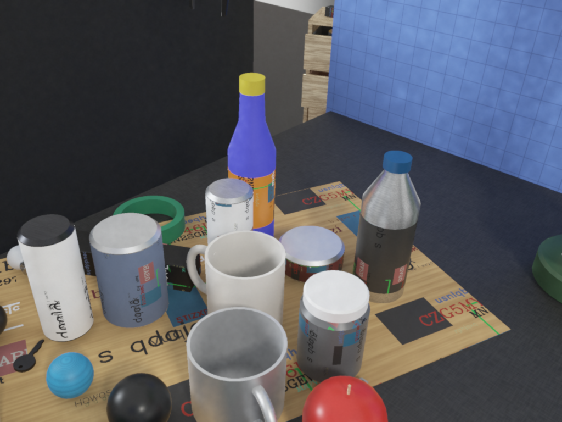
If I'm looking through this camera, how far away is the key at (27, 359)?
Its depth is about 0.571 metres.
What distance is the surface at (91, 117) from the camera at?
It's 1.031 metres away.
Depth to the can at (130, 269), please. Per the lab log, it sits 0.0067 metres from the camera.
That 0.0067 metres doesn't fit this picture. I'd estimate 0.569 metres.
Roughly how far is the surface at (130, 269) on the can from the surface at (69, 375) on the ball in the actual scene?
Straight line: 0.115 metres.
